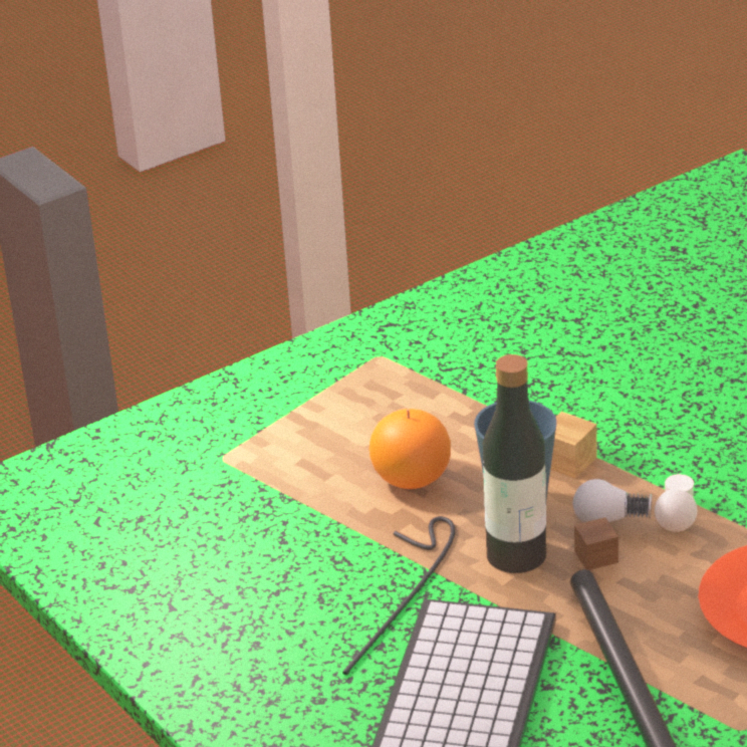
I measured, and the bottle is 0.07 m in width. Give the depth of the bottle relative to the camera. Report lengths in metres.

Depth: 2.73 m.

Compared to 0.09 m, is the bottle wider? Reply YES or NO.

NO.

